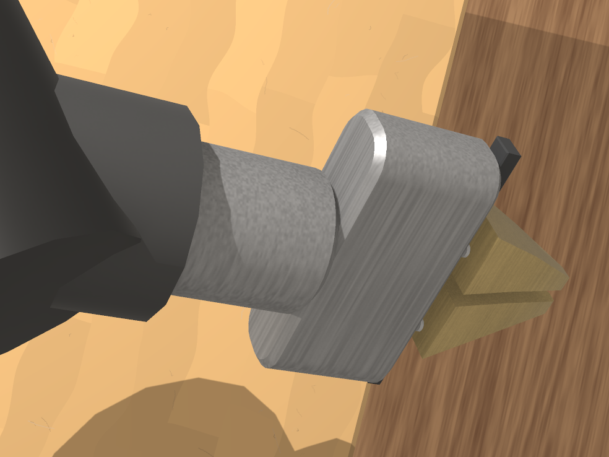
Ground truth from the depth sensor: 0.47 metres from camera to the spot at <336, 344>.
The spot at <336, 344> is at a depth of 0.47 metres.
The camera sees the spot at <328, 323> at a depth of 0.46 metres.
